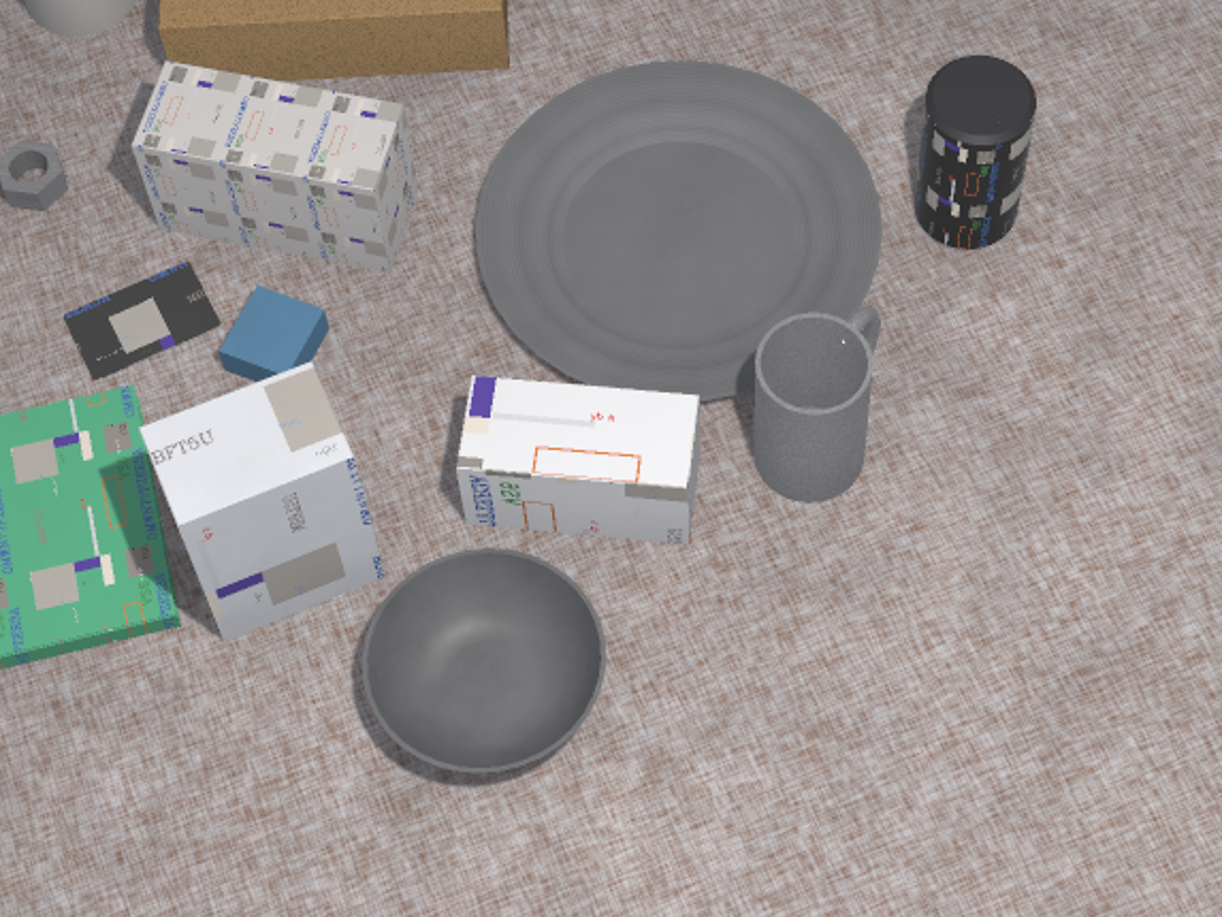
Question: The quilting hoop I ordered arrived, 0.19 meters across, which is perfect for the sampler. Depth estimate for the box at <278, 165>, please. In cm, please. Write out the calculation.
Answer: Actual span ≈ 10.9 cm
Edge pixels: (260, 246), (290, 83)
Span in the image = √((290 − 260)² + (246 − 83)²) = 166 px
Focal length ≈ 2650 px
Depth = focal length × actual span ÷ span in the image = 2650 × 10.9 ÷ 166 = 174.0 cm
